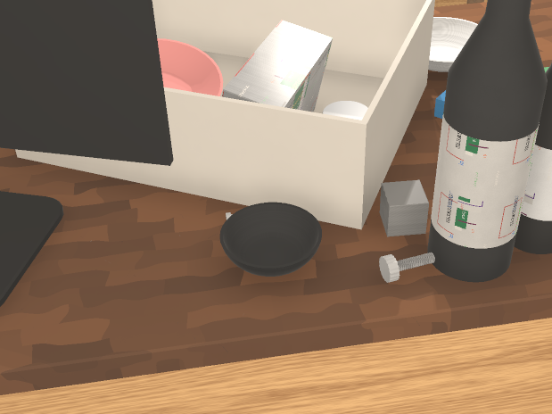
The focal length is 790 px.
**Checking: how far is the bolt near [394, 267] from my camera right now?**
About 27.3 inches.

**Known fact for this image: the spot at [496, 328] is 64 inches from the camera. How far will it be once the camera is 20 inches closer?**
That would be 44 inches.

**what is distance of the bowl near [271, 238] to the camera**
29.7 inches from the camera.

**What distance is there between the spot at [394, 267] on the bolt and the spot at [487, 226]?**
3.4 inches

